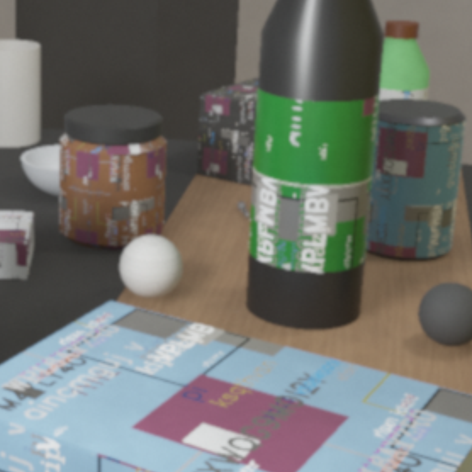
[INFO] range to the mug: 1176 millimeters
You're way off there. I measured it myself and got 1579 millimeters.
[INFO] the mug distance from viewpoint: 1579 millimeters
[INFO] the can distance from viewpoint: 1145 millimeters
